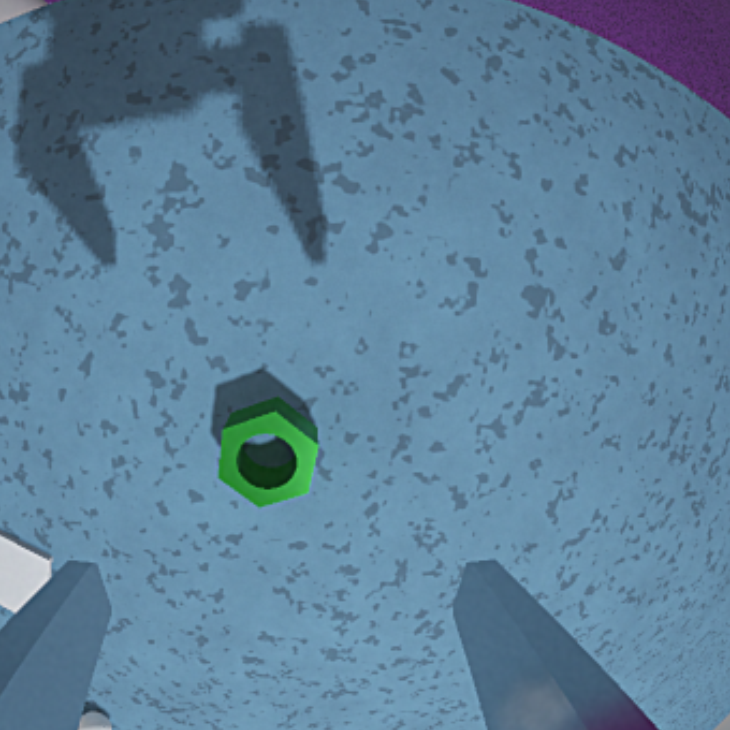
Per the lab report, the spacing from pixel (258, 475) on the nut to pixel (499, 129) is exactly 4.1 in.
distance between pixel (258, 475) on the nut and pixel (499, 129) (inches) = 4.1
